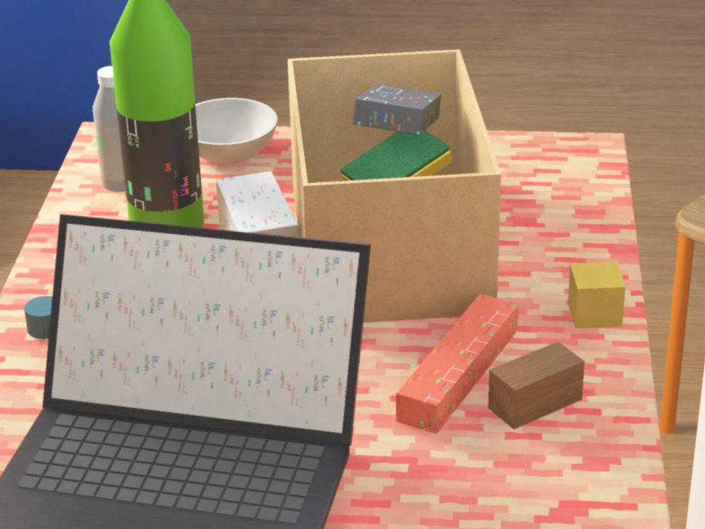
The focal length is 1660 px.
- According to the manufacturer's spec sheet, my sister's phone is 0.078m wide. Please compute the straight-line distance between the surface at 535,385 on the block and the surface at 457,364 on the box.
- ~0.09m.
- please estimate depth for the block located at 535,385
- ~1.59m.
